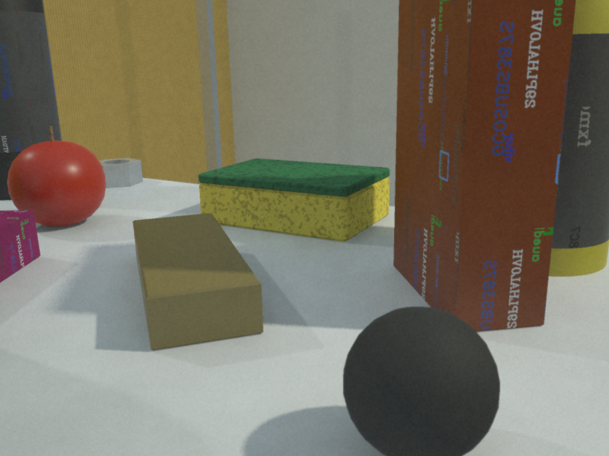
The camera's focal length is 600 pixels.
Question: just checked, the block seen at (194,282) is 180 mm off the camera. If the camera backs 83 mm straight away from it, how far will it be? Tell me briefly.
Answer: Going by the figure you gave, it's 263 mm.

